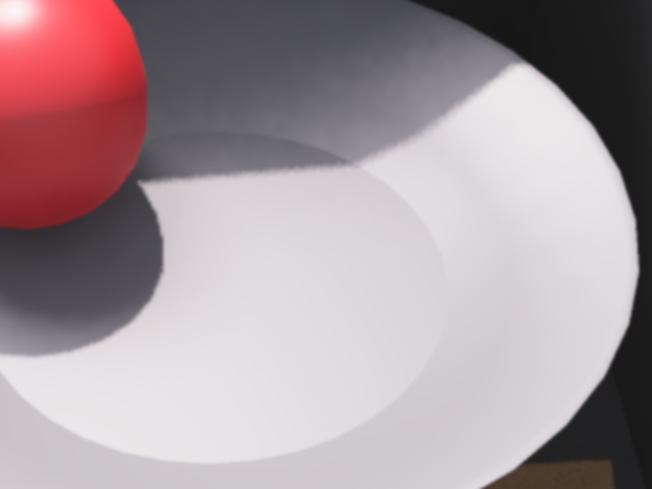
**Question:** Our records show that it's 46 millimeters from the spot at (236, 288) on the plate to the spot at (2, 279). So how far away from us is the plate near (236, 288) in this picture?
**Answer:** 397 millimeters

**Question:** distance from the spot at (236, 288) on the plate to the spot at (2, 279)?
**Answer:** 46 millimeters

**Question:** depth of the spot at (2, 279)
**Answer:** 397 millimeters

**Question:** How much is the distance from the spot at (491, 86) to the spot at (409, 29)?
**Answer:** 24 millimeters

